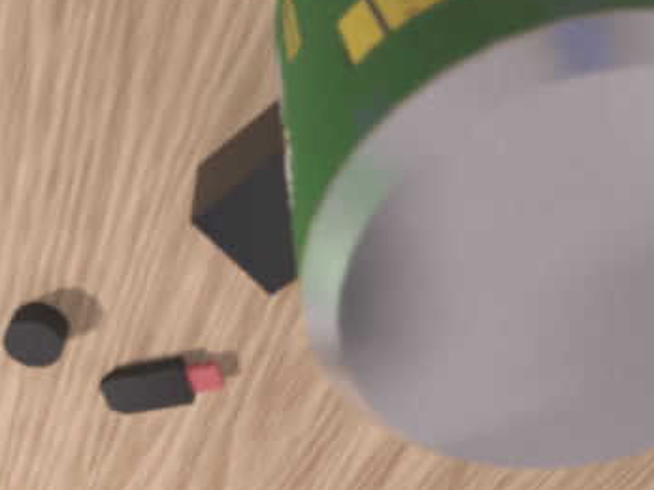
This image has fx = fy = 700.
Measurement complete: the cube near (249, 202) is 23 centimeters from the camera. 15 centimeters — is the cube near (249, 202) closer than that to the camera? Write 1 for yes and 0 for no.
0
